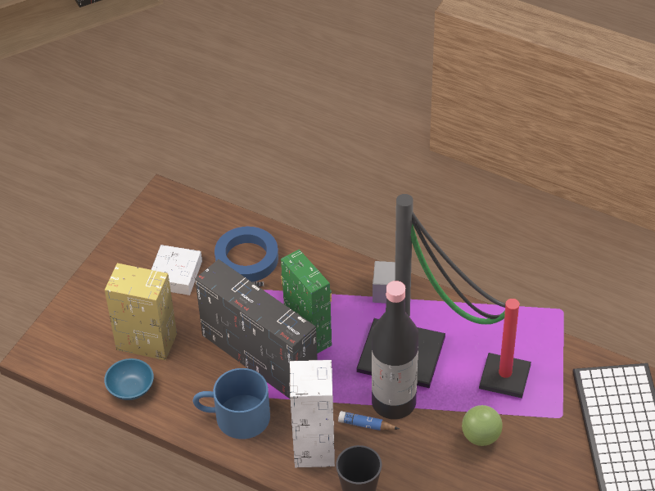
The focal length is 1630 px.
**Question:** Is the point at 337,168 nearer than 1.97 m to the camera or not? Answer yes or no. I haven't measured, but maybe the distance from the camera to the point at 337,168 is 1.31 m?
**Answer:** No

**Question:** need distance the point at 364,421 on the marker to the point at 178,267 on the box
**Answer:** 0.47 m

